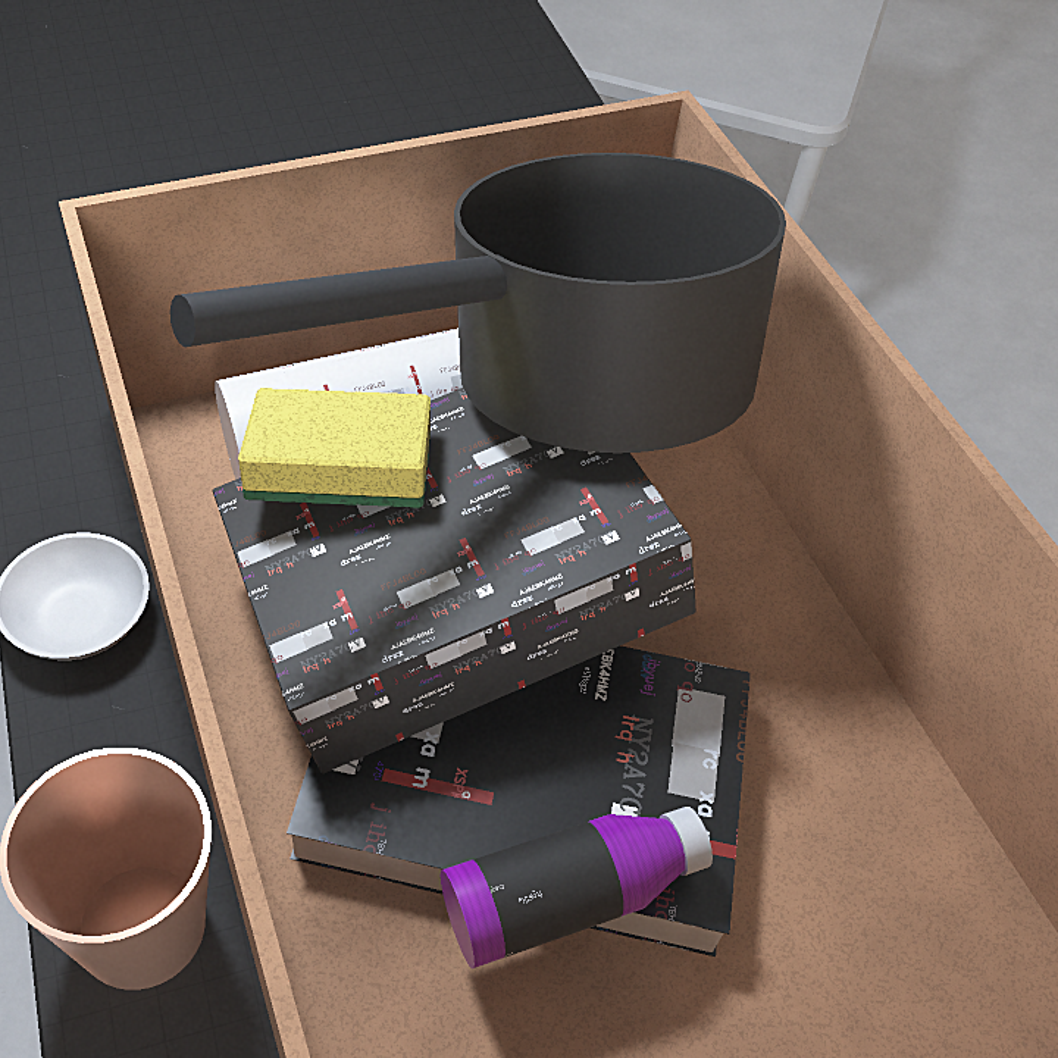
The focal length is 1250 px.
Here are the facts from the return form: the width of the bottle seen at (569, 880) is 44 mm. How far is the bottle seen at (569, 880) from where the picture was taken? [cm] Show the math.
Actual size = 4.4 cm (as stated)
Edge pixels: (562, 829), (594, 924)
Size in pixels = sqrt((594 - 562)^2 + (924 - 829)^2) = 100 px
Distance from the camera = focal length * actual size / size in pixels = 1250 * 4.4 / 100 = 55.0 cm
